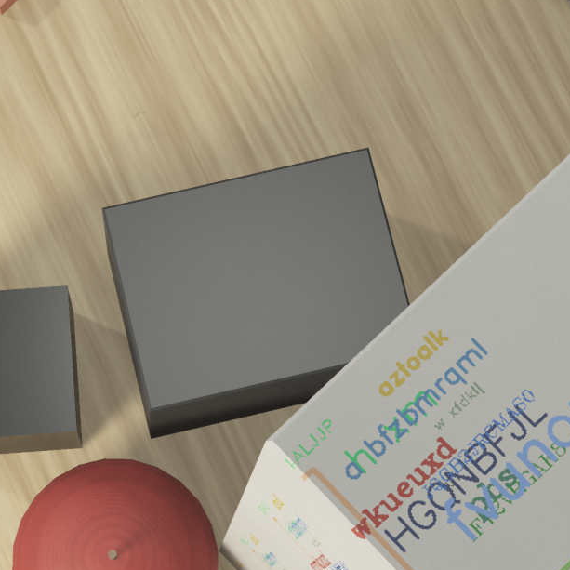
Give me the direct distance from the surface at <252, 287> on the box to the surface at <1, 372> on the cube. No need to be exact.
Close to 8 cm.
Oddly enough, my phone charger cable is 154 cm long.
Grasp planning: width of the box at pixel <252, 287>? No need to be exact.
That'd be about 8 cm.
